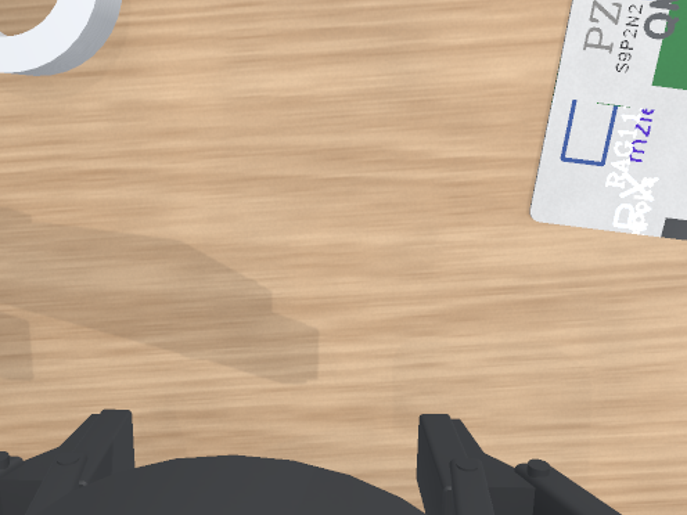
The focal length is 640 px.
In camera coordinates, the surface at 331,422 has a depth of 19.8 cm.
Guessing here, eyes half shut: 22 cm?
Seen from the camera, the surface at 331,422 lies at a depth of 19.8 cm.
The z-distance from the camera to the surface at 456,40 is 17.3 cm.
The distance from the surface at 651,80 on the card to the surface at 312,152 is 9.3 cm.
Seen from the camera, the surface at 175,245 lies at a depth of 18.3 cm.
